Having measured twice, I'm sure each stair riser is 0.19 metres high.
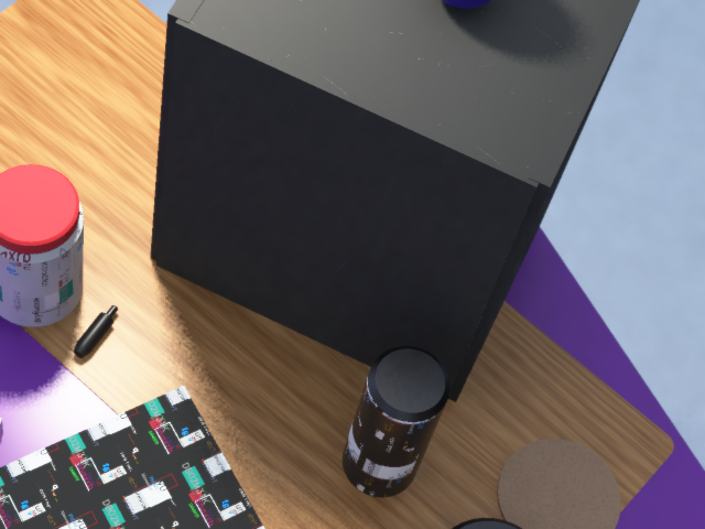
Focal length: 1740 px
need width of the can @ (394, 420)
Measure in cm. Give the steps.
Depth ~ 112.5 cm
Opposite edges: (357, 409), (431, 434)
Span in the image = sqrt((431 - 357)**2 + (434 - 409)**2) = 78 px
Actual span = depth * span in the image / focal length = 112.5 * 78 / 1740 = 5.0 cm
